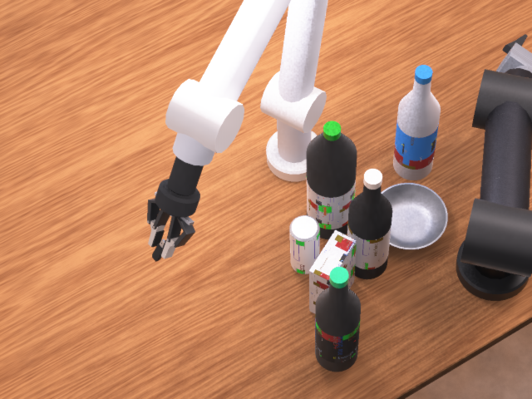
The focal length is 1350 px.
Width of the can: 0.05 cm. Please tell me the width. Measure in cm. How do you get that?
0.05 cm can't be right, so I'll go by the picture.
Distance from the camera ≈ 239.3 cm
Edges: (290, 244), (318, 244)
Size in the image = 318 − 290 = 28 px
Actual size = distance from the camera × size in the image ÷ focal length = 239.3 × 28 ÷ 1350 = 5.0 cm
